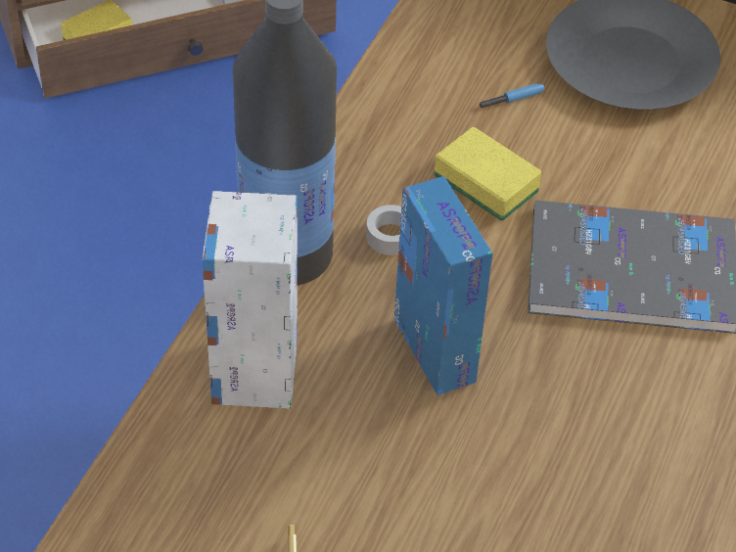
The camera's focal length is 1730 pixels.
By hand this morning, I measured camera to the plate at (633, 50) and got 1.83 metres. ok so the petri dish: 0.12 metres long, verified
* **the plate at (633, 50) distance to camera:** 1.83 metres
